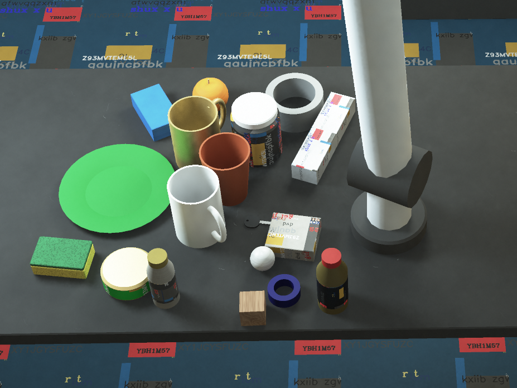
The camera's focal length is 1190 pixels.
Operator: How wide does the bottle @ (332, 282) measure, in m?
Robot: approx. 0.05 metres
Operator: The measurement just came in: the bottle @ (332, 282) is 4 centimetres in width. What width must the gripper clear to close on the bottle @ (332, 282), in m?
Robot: 0.04 metres
